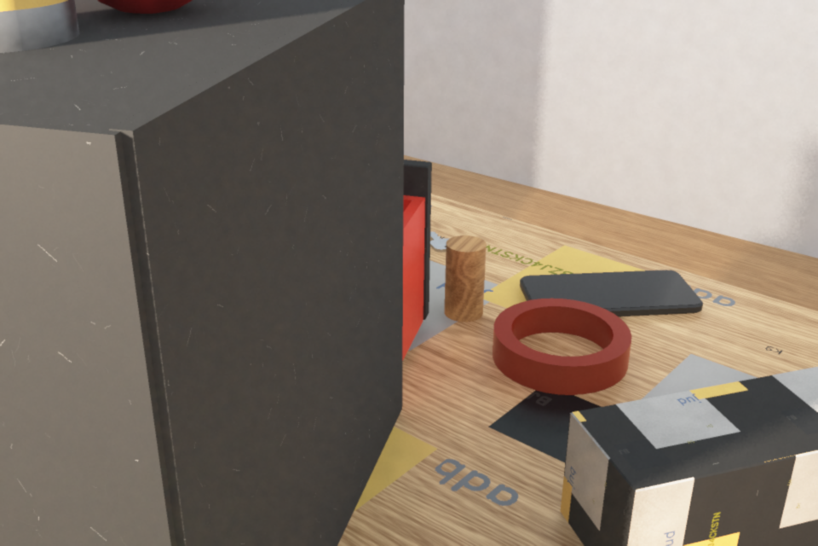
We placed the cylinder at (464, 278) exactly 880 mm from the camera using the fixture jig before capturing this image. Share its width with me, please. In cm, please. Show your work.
Distance = 88.0 cm (as stated)
Opposite edges: (445, 278), (484, 279)
Apparent span = √((484 − 445)² + (279 − 278)²) = 39 px
Focal length ≈ 920 px
Actual span = distance × apparent span / focal length = 88.0 × 39 / 920 = 3.7 cm
